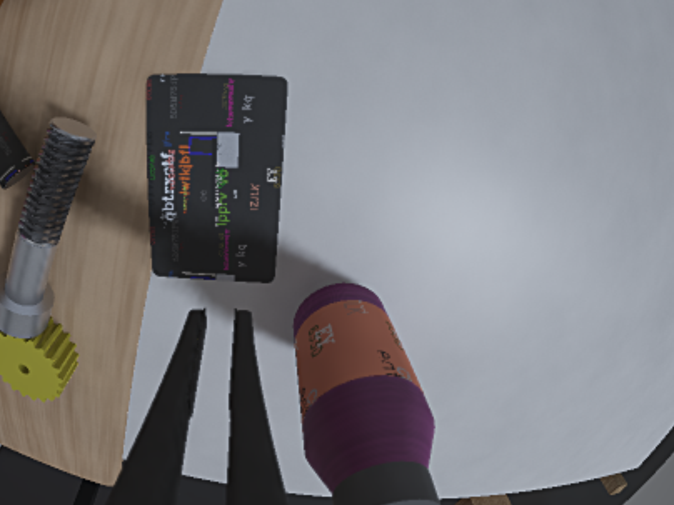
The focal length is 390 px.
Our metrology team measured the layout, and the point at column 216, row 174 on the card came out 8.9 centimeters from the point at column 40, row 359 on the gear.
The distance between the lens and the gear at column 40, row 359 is 10.1 centimeters.
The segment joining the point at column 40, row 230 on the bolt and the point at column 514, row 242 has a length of 15.1 centimeters.
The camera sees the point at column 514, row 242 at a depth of 13 centimeters.
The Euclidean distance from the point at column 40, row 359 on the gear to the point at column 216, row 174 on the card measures 8.9 centimeters.
